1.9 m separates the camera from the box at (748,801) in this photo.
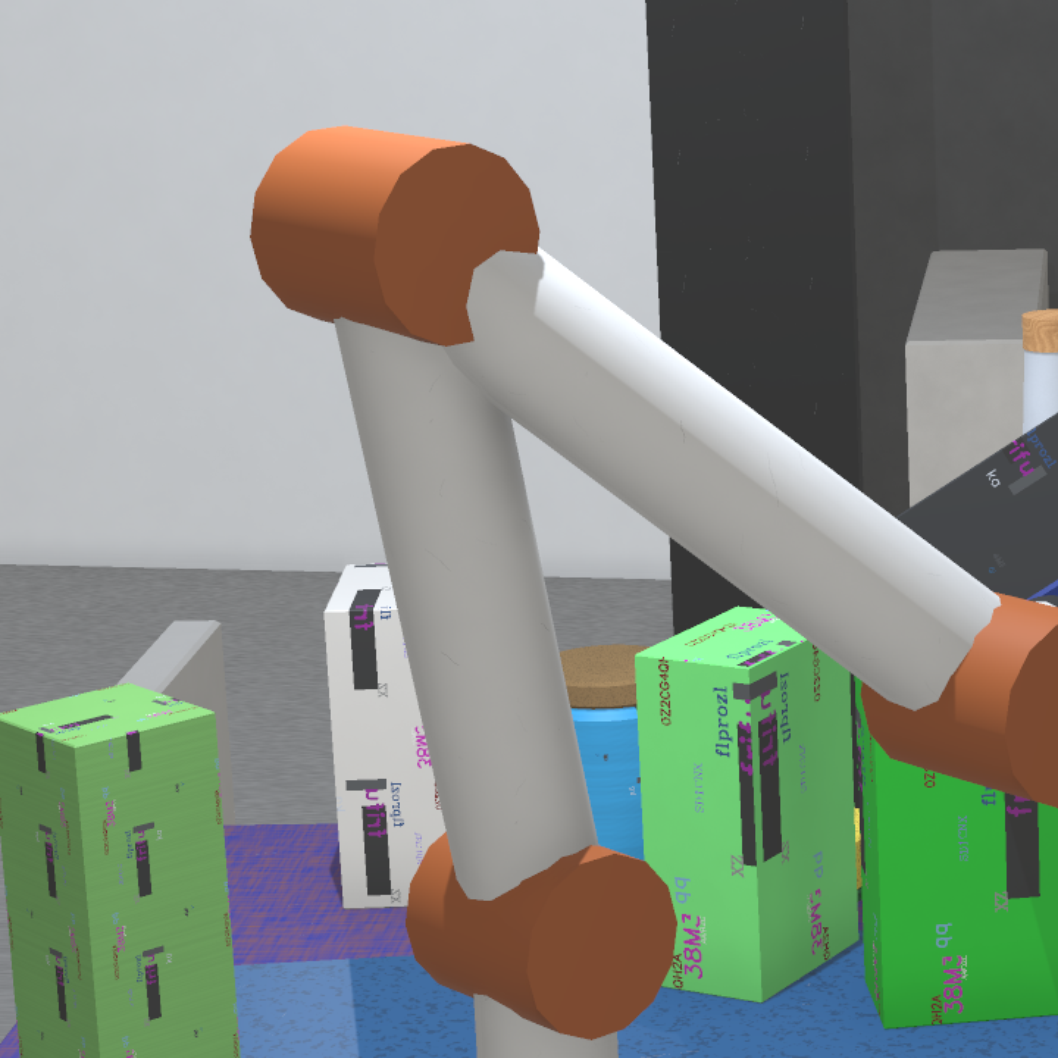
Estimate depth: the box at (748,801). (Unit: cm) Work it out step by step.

Depth ≈ 190.0 cm, as given
There's nothing to calculate: the depth is 190.0 cm.
